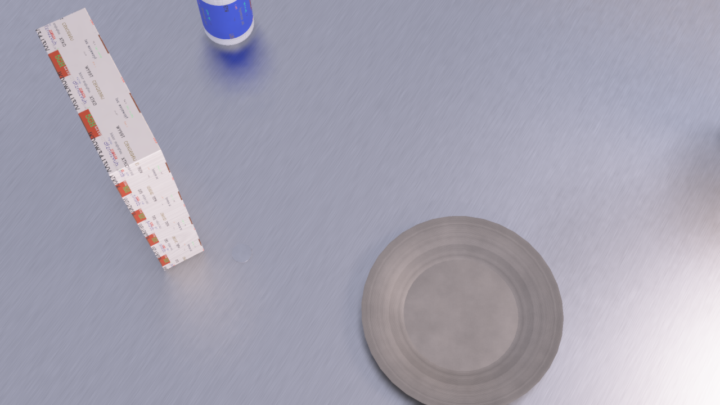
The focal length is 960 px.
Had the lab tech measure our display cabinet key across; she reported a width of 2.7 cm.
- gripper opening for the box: 5.4 cm
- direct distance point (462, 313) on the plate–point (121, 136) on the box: 47.3 cm
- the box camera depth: 92.4 cm
